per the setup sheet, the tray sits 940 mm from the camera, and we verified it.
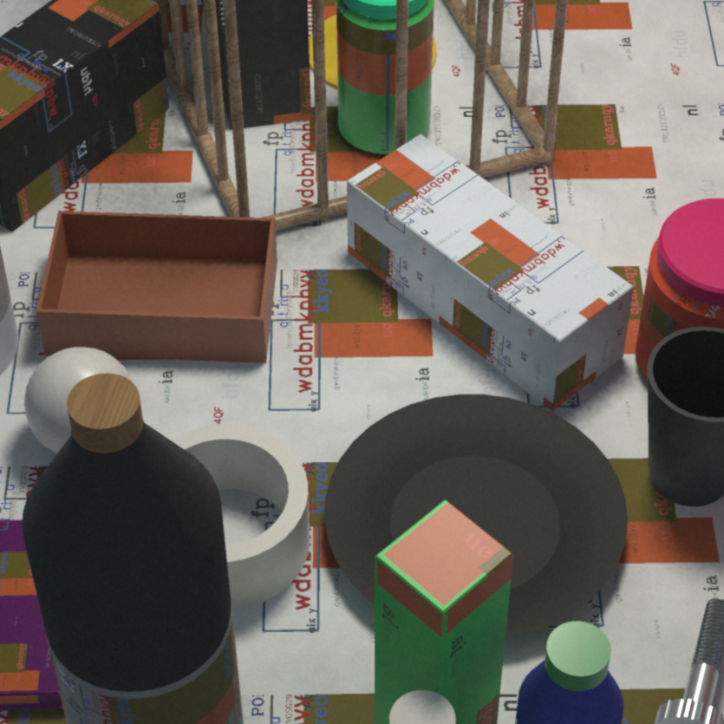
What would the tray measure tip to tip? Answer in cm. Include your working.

Distance from the camera = 94.0 cm (from the question)
Endpoints: (42, 282), (273, 290)
Size in the image = sqrt((273 - 42)^2 + (290 - 282)^2) = 231 px
Focal length ≈ 1910 px
Physical size = distance from the camera * size in the image / focal length = 94.0 * 231 / 1910 = 11.4 cm
